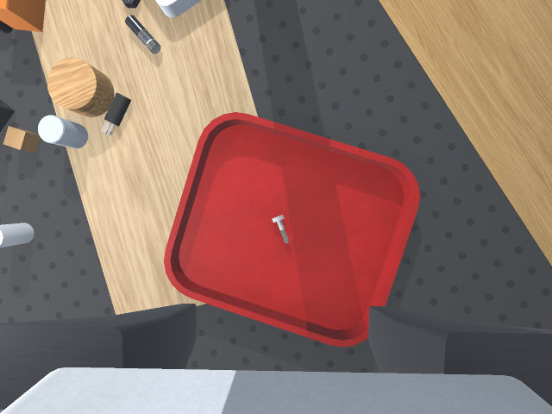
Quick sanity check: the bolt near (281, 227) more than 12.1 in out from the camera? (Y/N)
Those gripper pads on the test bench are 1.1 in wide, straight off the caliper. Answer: Y
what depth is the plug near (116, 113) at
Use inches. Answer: ~15.2 in
